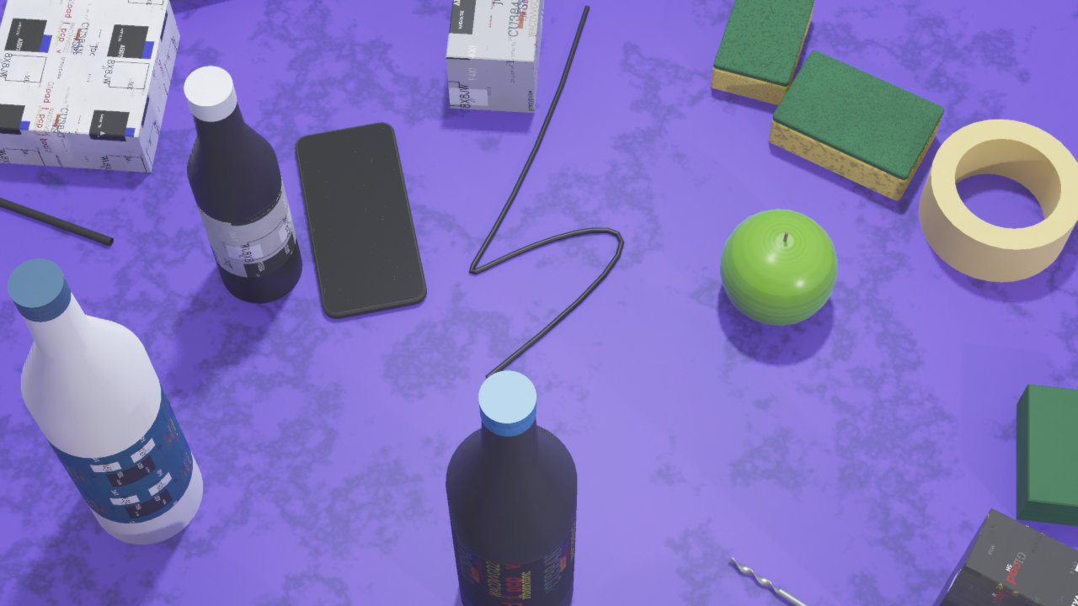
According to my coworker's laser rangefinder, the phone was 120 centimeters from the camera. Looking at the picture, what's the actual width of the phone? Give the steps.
Distance ≈ 120.0 cm (as stated)
Edges: (309, 229), (410, 211)
Span in pixels = √((410 - 309)² + (229 - 211)²) = 103 px
Focal length ≈ 1770 px
Physical span = distance × span in pixels / focal length = 120.0 × 103 / 1770 = 7.0 cm
